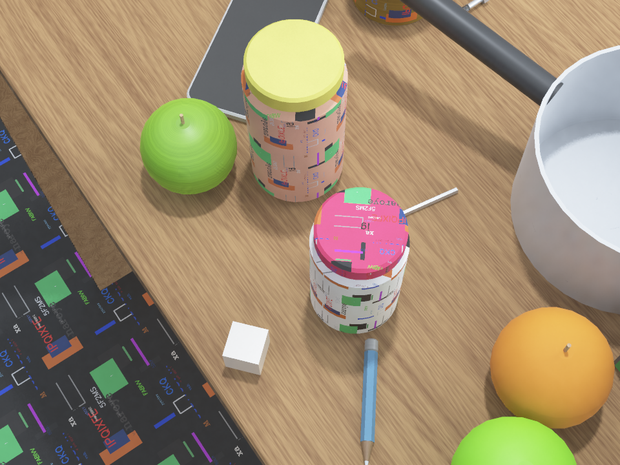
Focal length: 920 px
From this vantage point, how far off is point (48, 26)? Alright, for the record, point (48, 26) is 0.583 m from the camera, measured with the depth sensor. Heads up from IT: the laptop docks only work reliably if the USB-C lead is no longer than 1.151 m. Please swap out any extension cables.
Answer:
0.583 m
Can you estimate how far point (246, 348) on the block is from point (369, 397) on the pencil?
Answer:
0.068 m
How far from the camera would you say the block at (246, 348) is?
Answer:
0.472 m
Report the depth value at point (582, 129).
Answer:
0.546 m
